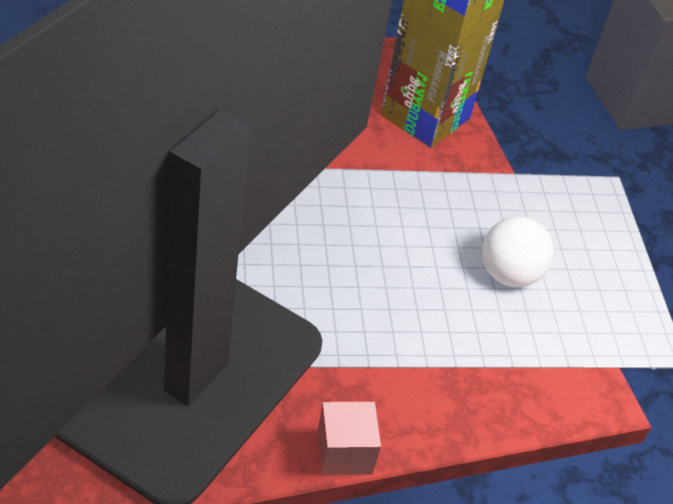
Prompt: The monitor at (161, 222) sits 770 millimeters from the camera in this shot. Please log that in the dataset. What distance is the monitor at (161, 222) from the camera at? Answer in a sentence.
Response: That's 770 millimeters.

